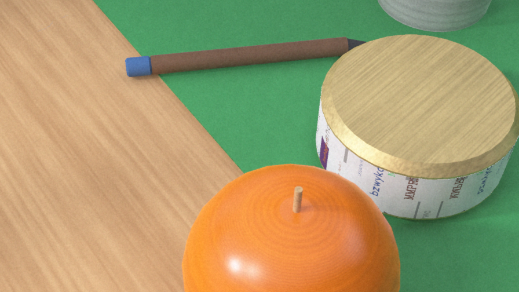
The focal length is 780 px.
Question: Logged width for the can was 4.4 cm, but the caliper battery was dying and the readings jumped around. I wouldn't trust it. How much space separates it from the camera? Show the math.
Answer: Actual size ≈ 8.1 cm
Edge pixels: (319, 114), (516, 139)
Size in pixels = √((516 - 319)² + (139 - 114)²) = 199 px
Distance = focal length × actual size / size in pixels = 780 × 8.1 / 199 = 31.7 cm
